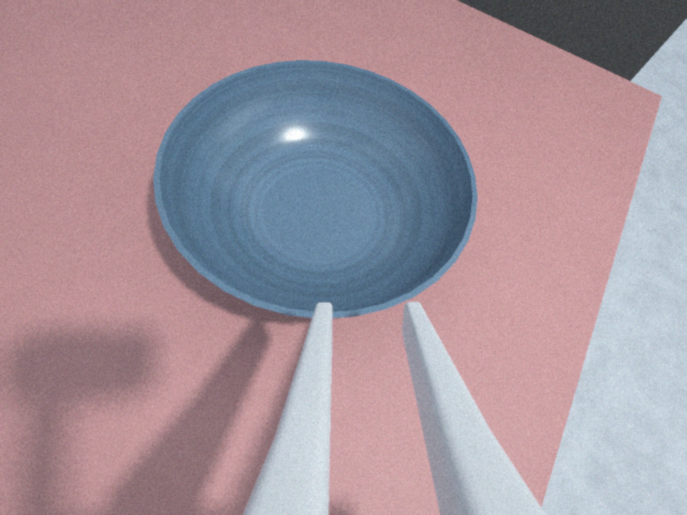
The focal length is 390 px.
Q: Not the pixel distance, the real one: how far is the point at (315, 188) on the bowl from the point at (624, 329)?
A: 1.059 metres
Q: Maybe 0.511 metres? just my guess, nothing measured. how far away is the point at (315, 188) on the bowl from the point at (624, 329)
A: 1.059 metres
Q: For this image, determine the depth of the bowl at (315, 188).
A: 0.265 metres
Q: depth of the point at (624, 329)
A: 0.994 metres
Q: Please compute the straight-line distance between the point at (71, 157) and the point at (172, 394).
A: 0.174 metres
